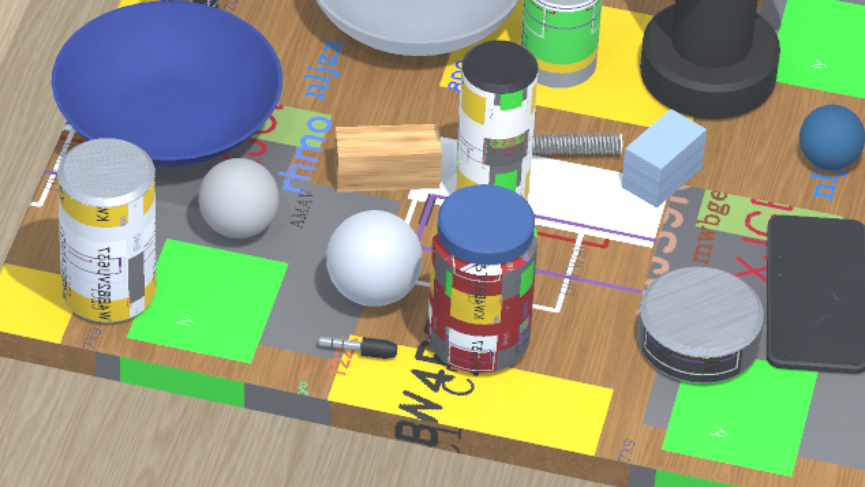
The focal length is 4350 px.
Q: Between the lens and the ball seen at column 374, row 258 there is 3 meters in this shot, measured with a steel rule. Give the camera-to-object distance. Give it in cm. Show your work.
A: Distance from the camera = 300.0 cm (from the question)
No estimate is needed, so the answer is 300.0 cm.
